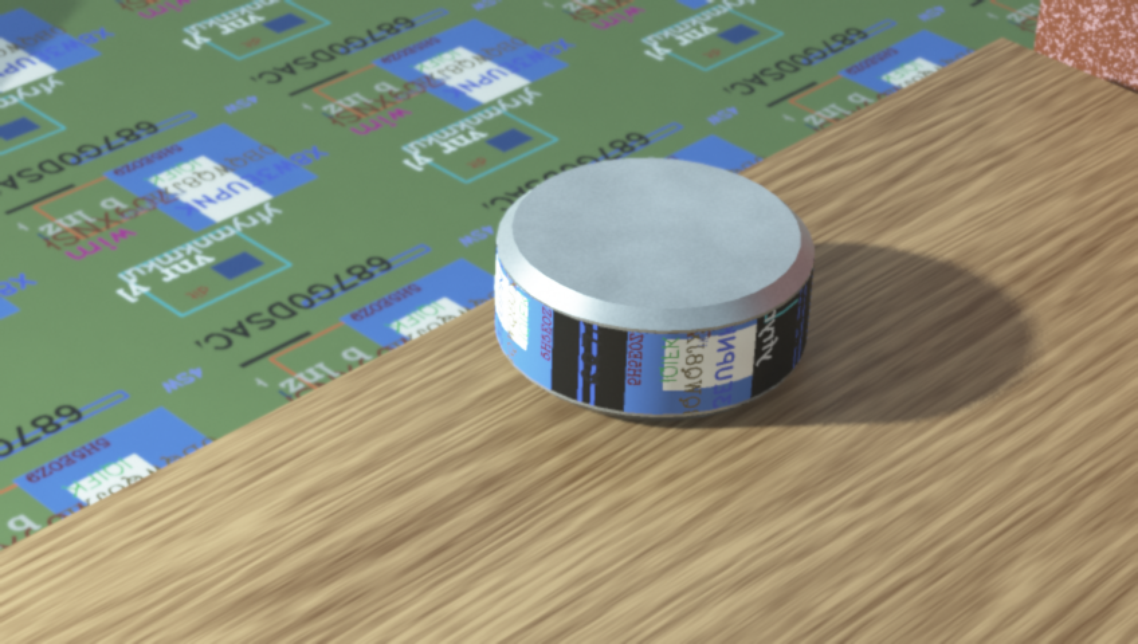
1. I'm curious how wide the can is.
Maybe 8.3 cm.
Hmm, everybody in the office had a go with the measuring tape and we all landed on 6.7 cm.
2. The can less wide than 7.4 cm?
yes
